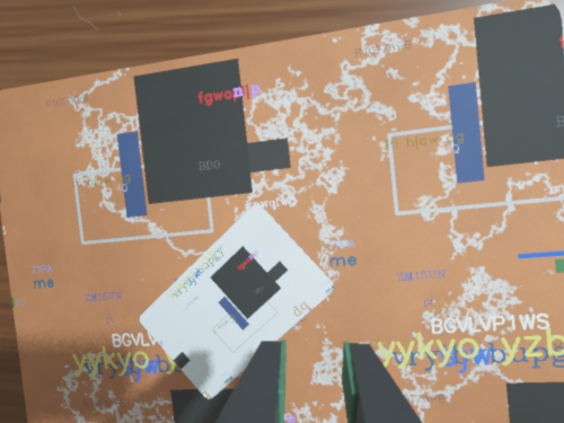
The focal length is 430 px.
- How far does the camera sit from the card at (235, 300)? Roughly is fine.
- 21 centimeters, roughly.
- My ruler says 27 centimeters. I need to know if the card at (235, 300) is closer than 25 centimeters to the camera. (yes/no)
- No
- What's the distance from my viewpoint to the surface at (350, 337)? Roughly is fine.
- Depth: 26 centimeters.
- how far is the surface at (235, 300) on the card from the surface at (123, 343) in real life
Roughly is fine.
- I get 8 centimeters.
